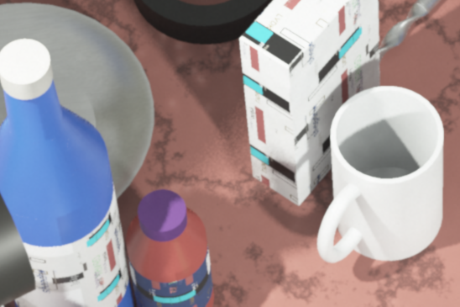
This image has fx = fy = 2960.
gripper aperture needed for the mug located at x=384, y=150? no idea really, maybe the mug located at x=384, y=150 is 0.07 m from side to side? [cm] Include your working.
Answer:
Distance ≈ 188.7 cm
Edges: (333, 174), (442, 175)
Span in pixels = √((442 − 333)² + (175 − 174)²) = 109 px
Physical span = distance × span in pixels / focal length = 188.7 × 109 / 2960 = 6.9 cm
